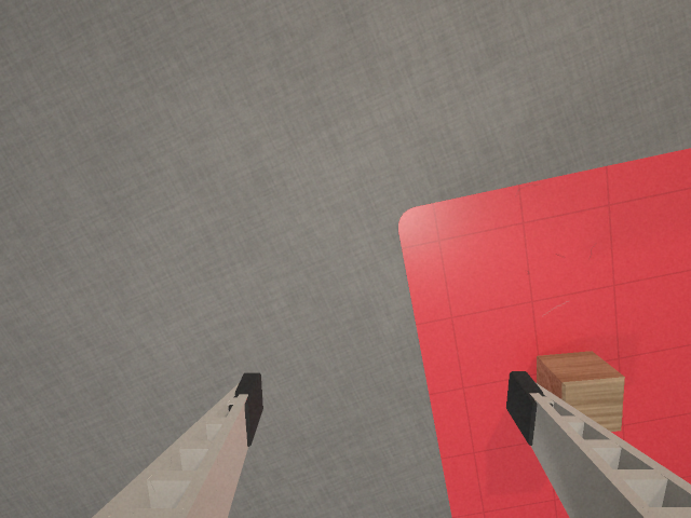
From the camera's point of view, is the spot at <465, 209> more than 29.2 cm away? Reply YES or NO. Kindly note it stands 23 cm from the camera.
NO

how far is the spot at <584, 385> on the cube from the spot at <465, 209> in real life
11.2 cm

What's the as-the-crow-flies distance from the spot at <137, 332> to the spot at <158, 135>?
11.6 cm

